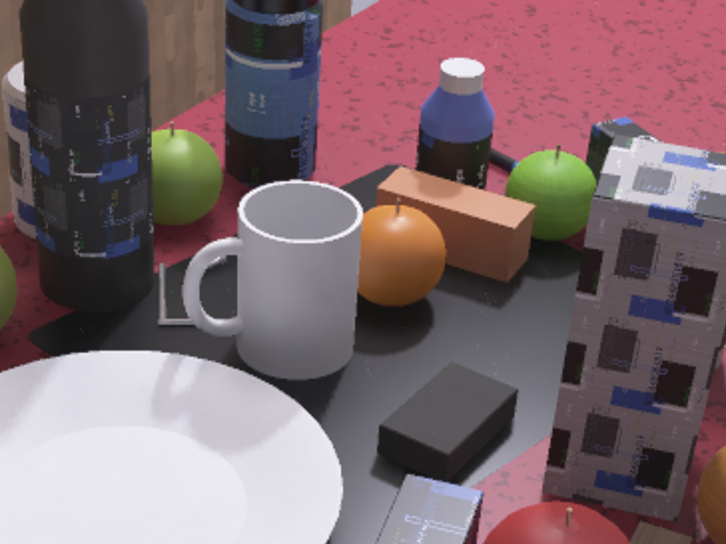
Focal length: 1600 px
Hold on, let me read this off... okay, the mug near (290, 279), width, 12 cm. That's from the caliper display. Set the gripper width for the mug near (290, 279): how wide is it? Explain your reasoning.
Real span ≈ 12.0 cm (your figure)
There's nothing to calculate: the width is 12.0 cm.
